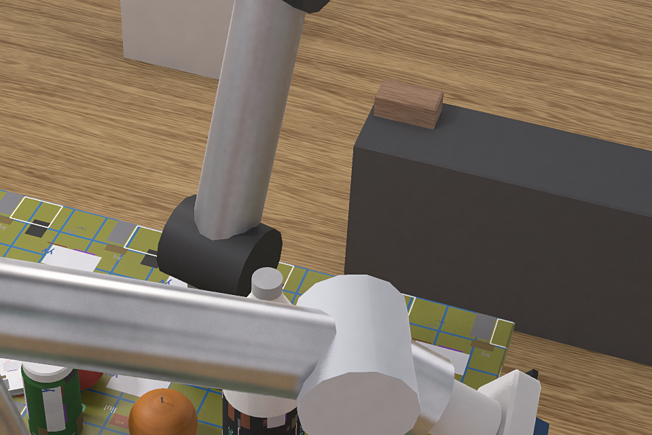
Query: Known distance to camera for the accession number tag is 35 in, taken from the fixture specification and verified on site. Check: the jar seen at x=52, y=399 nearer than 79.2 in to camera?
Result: yep
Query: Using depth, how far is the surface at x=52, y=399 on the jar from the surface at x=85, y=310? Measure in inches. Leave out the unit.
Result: 22.4
